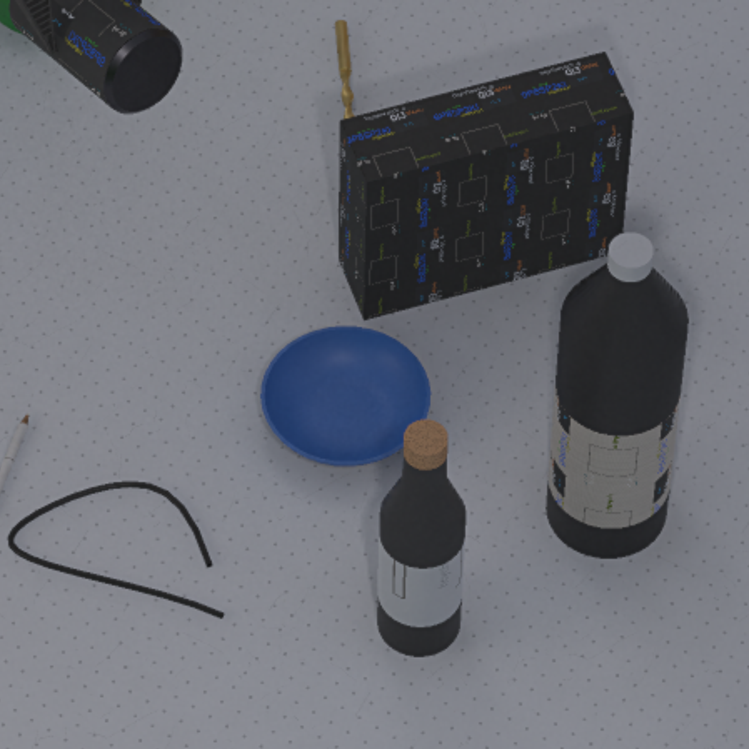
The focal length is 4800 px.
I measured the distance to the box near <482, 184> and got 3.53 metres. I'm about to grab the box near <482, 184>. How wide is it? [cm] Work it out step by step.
Depth = 353.0 cm (your figure)
Endpoints: (340, 223), (629, 148)
Size in the image = sqrt((629 - 340)**2 + (223 - 148)**2) = 299 px
Physical size = depth * size in the image / focal length = 353.0 * 299 / 4800 = 22.0 cm
